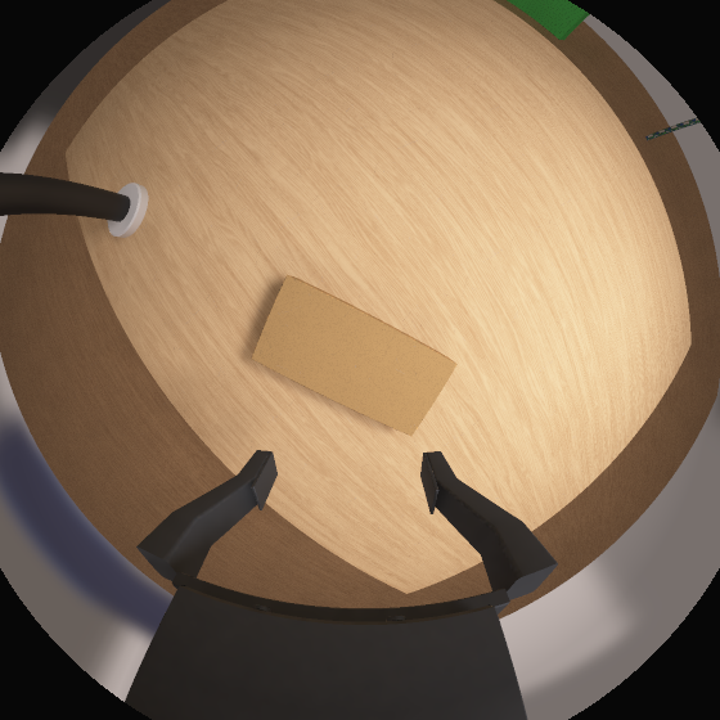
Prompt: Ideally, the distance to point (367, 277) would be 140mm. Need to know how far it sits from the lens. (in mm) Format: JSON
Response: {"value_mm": 281}

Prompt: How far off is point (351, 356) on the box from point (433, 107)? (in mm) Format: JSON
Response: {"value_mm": 356}

